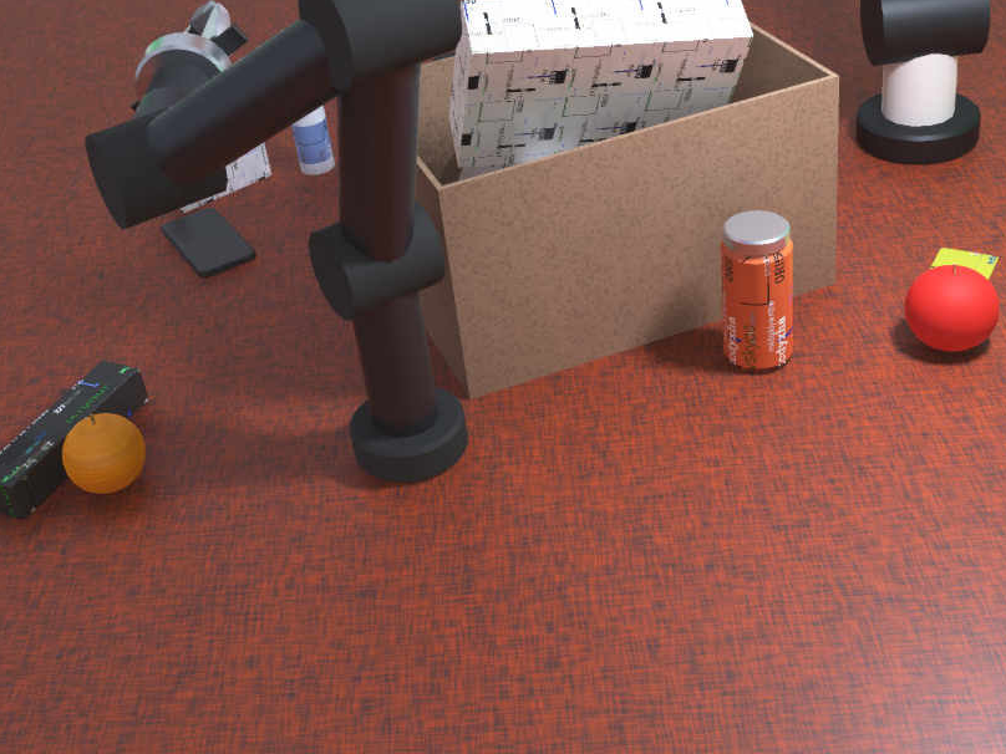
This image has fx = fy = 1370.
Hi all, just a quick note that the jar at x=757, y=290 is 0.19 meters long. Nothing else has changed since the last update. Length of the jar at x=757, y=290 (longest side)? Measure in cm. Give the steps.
Real size = 19.0 cm, as given
So the length is 19.0 cm.
